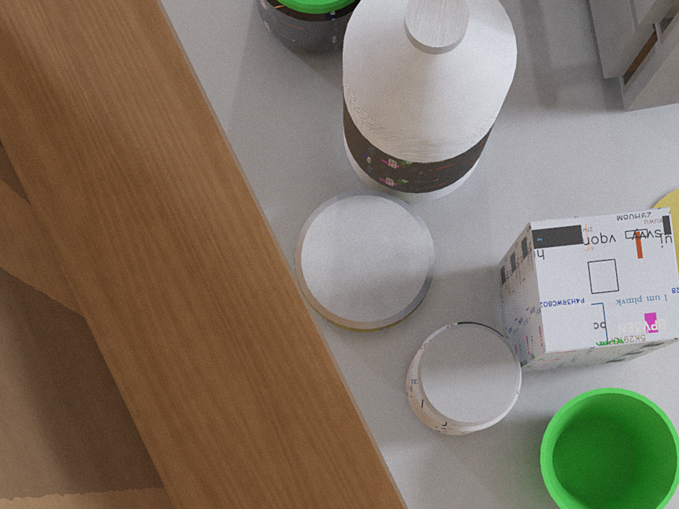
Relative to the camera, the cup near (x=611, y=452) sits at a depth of 1182mm.
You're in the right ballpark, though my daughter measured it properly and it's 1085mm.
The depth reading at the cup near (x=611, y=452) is 1085mm.
